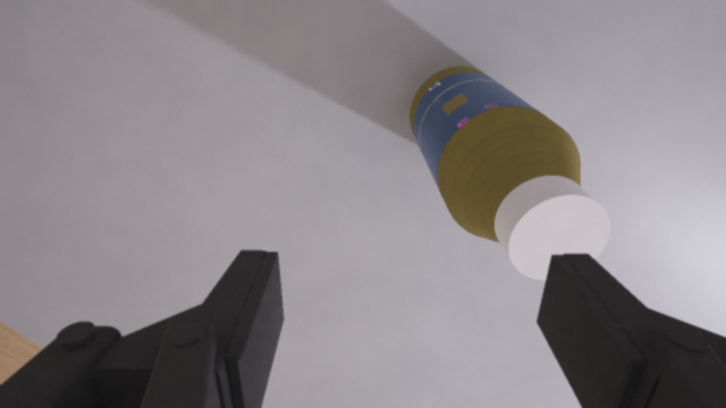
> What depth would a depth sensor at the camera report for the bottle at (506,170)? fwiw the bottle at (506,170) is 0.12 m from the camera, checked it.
0.12 m
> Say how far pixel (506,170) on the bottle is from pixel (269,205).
0.137 m
